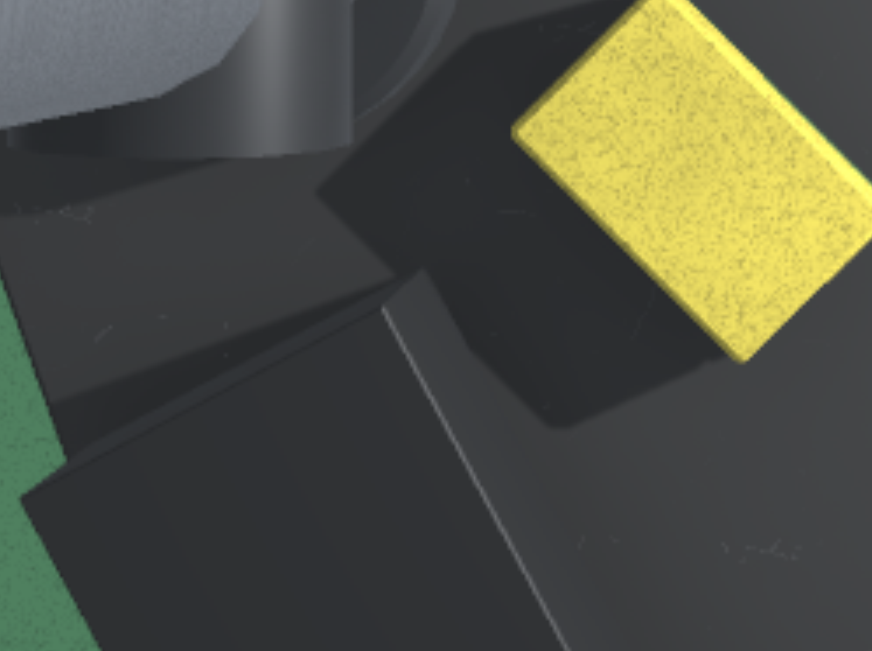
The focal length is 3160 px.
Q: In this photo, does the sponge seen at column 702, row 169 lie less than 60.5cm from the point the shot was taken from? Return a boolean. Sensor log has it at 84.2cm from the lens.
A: false
